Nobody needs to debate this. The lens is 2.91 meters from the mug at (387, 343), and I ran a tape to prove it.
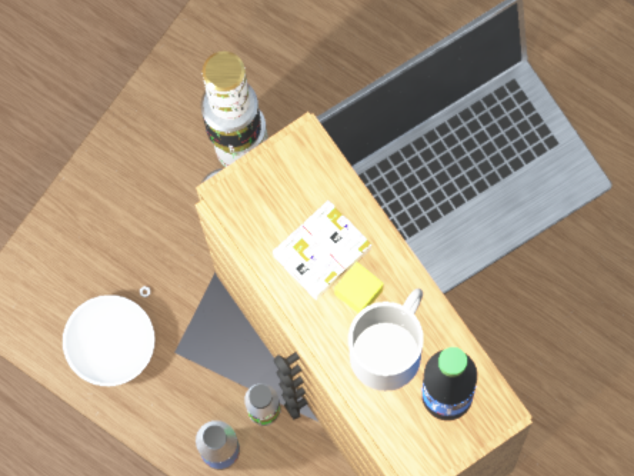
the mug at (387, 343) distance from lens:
2.91 meters.
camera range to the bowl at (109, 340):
3.36 meters.
